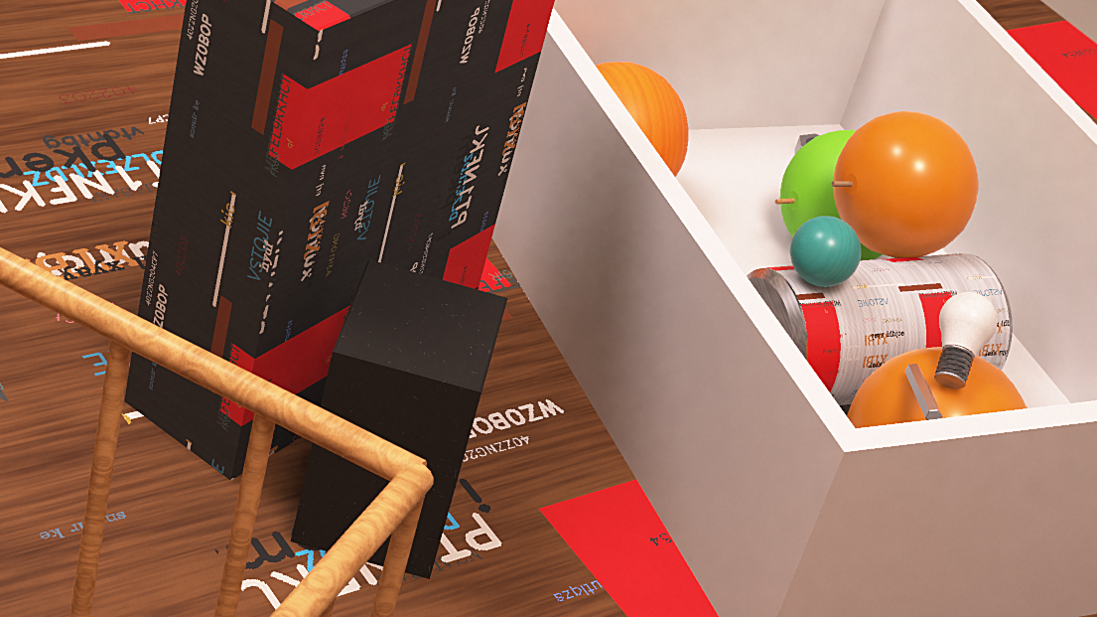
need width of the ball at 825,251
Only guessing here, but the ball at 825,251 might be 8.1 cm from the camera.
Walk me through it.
Depth ≈ 95.6 cm
Endpoints: (790, 251), (860, 251)
Apparent span = 860 - 790 = 70 px
Focal length ≈ 2160 px
Actual span = depth × apparent span / focal length = 95.6 × 70 / 2160 = 3.1 cm
